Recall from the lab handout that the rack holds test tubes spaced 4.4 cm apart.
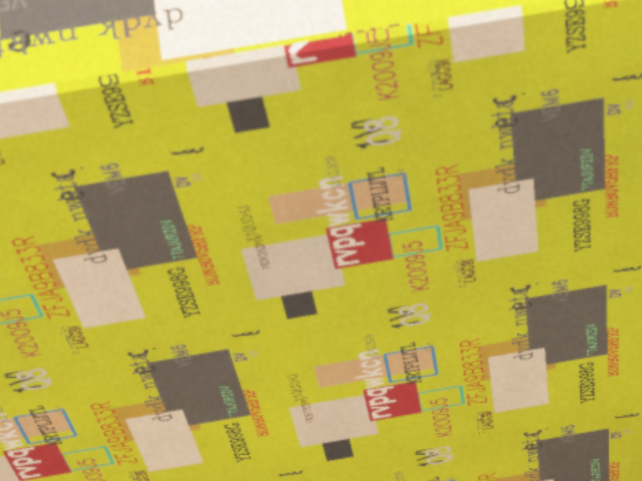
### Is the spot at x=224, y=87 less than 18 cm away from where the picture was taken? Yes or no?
No.

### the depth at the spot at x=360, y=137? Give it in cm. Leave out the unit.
29.4

